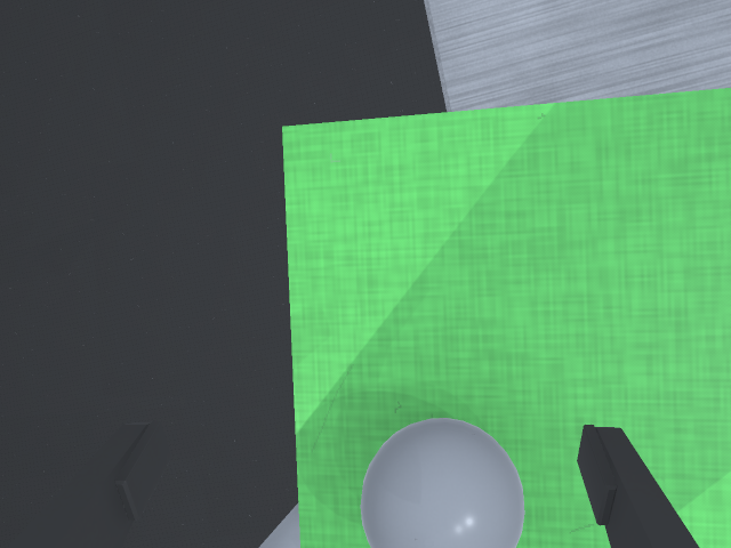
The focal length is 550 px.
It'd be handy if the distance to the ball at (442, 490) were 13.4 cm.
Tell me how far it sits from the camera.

Somewhere near 16.3 cm.

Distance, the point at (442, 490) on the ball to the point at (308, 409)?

approx 8.1 cm

